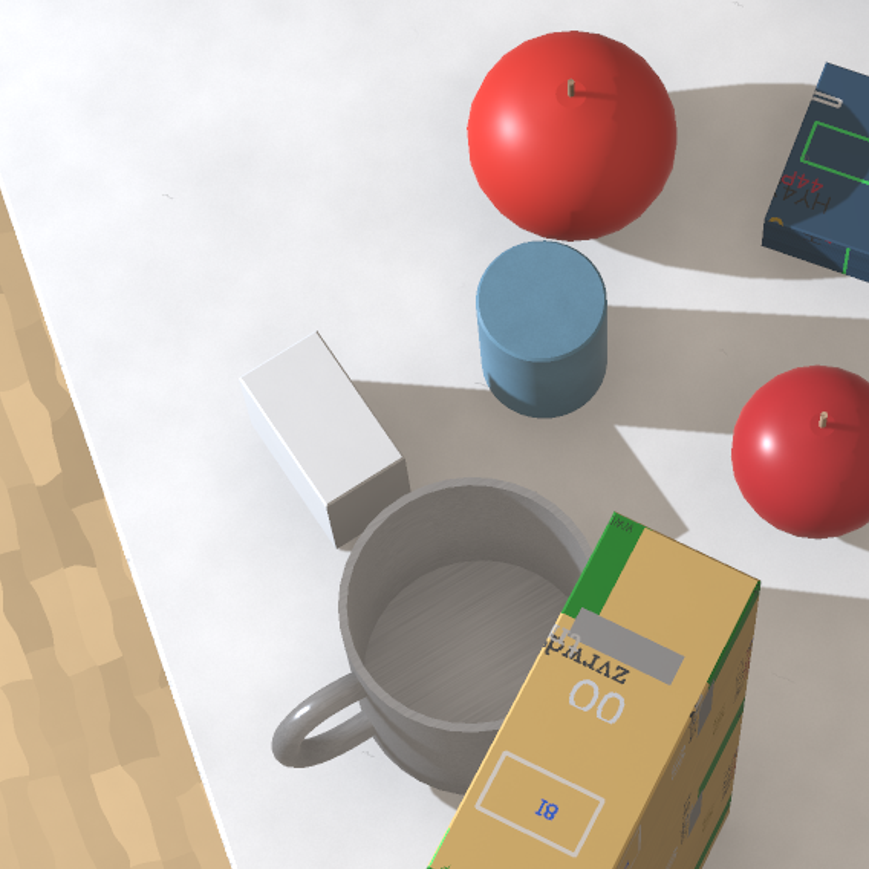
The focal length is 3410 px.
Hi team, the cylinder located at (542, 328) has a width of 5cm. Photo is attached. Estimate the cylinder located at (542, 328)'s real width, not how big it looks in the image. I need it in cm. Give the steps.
Physical size ≈ 5.0 cm (given)
No estimate is needed, so the answer is 5.0 cm.
